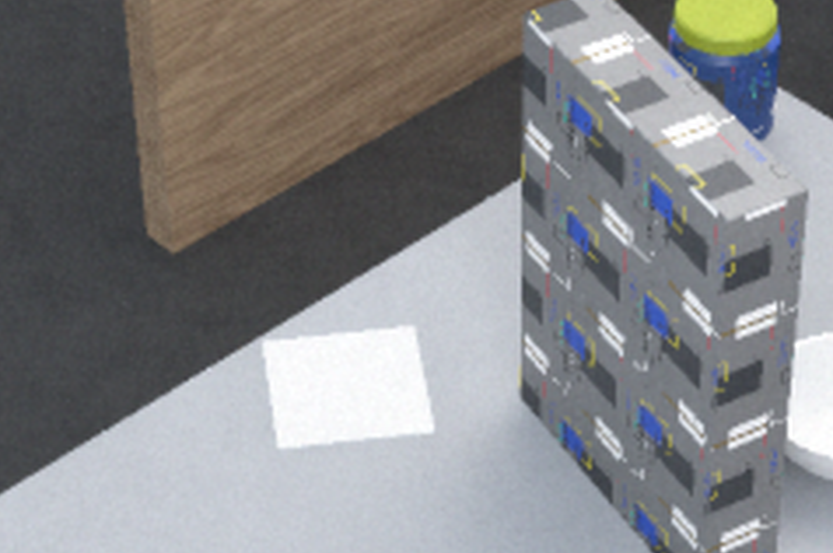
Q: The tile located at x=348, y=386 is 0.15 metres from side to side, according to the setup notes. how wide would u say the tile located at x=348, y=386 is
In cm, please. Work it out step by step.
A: True size = 15.0 cm (as stated)
So the width is 15.0 cm.
